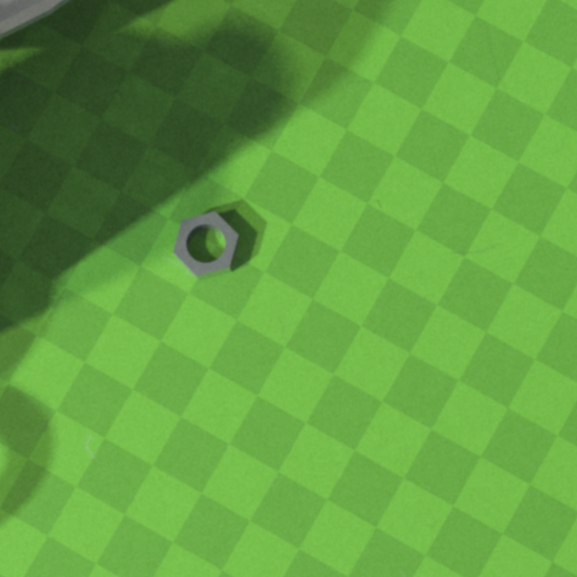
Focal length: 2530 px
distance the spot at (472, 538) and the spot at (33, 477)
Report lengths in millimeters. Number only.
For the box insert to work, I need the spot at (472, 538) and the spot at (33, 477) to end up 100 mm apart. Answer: 120
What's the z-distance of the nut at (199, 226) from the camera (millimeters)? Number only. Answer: 692
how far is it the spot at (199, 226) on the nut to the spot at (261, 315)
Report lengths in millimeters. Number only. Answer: 30
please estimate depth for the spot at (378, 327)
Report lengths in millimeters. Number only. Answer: 693
